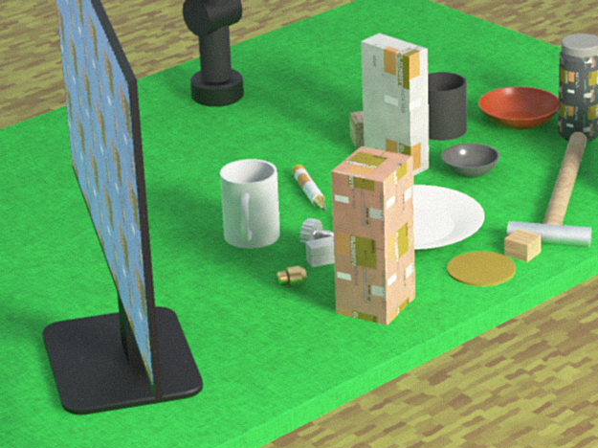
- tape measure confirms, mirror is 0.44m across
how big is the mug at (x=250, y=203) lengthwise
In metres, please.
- Approximately 0.12m
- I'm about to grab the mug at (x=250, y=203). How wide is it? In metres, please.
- Approximately 0.07m
